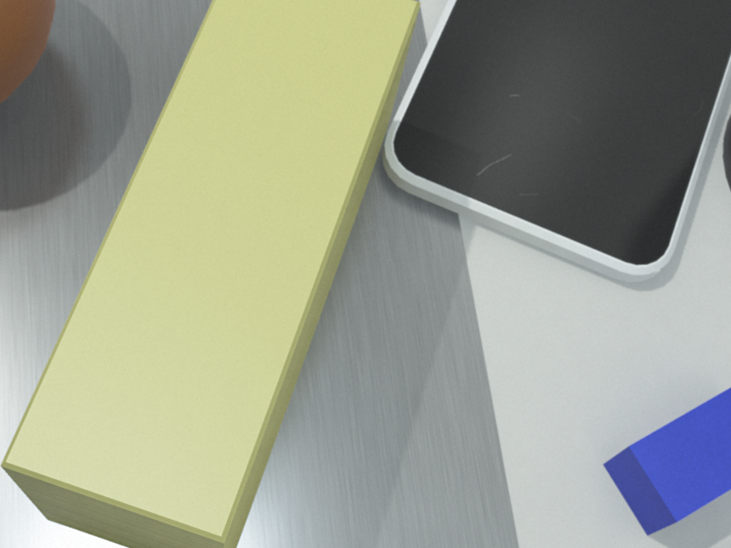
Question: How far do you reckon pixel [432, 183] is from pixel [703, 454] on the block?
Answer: 9 cm

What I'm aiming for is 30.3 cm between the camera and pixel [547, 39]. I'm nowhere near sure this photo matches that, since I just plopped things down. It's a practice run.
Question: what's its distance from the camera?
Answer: 30.5 cm

